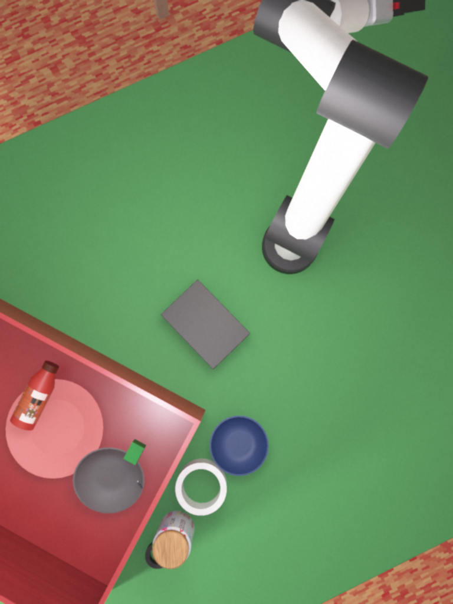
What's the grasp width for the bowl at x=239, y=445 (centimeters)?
About 11.6 centimeters.
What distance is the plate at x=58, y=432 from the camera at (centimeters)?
About 113.5 centimeters.
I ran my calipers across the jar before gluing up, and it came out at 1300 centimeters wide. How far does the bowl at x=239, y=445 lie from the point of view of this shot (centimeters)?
About 113.4 centimeters.
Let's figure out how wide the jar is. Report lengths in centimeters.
It looks closer to 6.6 centimeters, so I'd double-check that 1300 centimeters.
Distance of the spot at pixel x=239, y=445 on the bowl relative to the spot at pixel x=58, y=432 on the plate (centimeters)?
About 36.7 centimeters.
